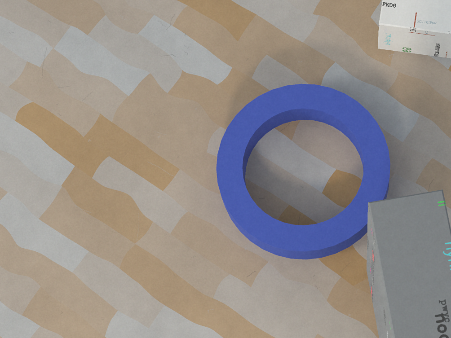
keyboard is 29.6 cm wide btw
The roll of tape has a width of 10.8 cm.
